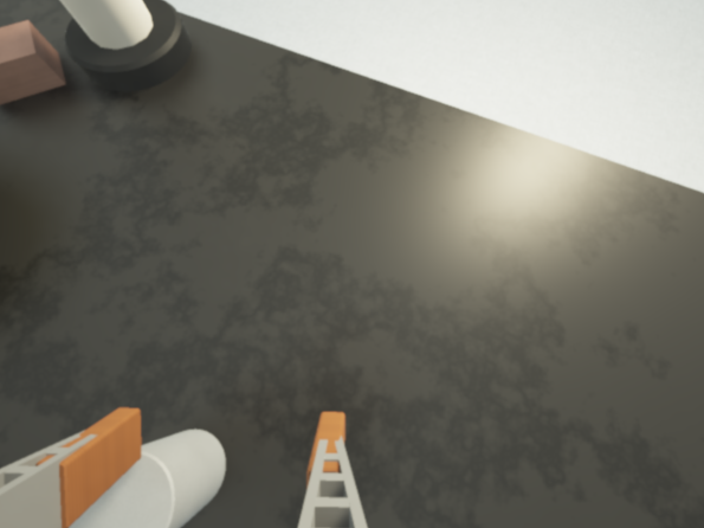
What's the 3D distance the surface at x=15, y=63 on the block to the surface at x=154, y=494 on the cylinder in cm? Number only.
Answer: 31
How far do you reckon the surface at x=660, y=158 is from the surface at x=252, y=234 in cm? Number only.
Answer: 157.7
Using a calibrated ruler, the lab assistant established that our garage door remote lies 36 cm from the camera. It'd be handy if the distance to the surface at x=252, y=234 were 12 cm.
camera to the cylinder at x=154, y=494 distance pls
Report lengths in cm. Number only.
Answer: 12
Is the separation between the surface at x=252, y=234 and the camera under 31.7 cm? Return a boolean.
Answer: true
